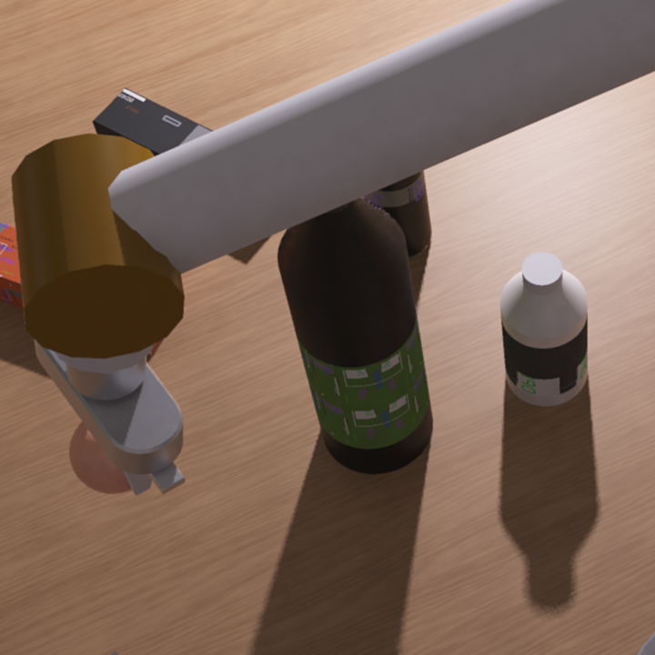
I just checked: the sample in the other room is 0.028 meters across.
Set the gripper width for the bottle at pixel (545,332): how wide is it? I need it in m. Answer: Roughly 0.06 meters
